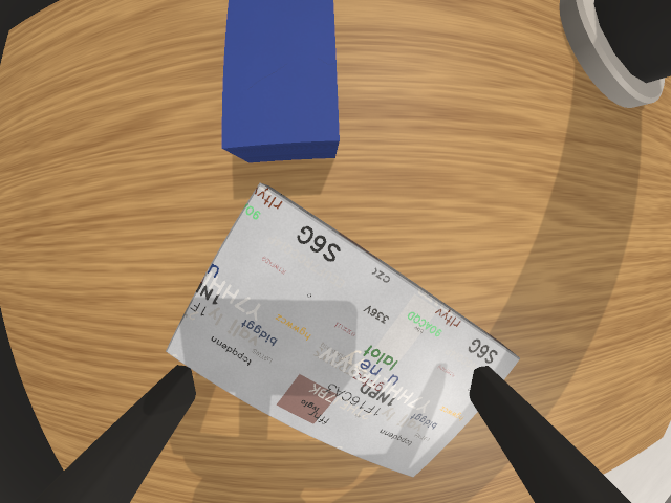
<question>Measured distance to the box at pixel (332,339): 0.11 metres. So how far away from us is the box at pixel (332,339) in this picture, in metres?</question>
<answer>0.11 metres</answer>
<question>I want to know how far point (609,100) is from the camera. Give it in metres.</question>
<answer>Approximately 0.119 metres</answer>
